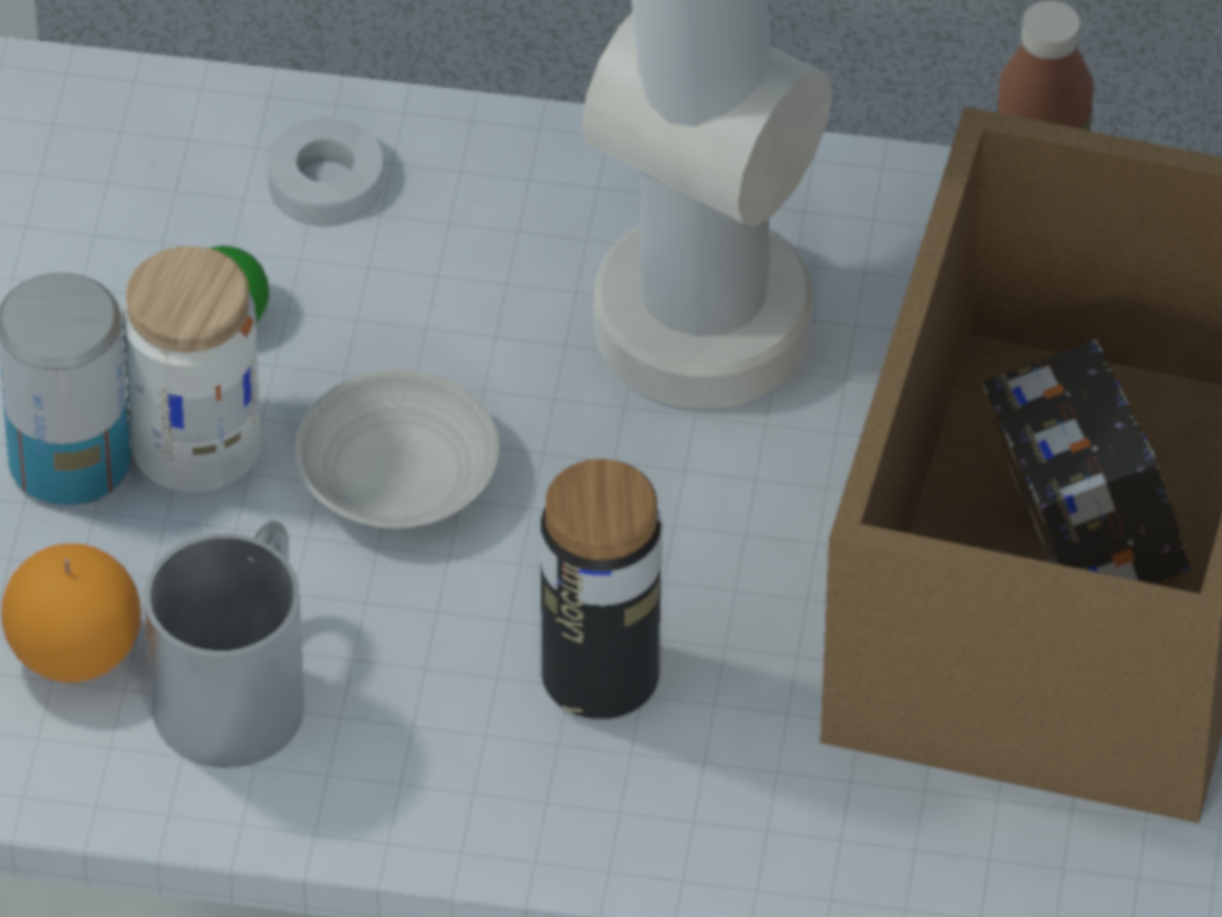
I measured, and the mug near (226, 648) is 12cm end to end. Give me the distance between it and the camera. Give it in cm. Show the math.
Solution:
True size ≈ 12.0 cm (given)
Edge pixels: (218, 534), (233, 767)
Apparent size = √((233 - 218)² + (767 - 534)²) = 233 px
Focal length ≈ 7600 px
Depth = focal length · true size / apparent size = 7600 · 12.0 / 233 = 391.4 cm
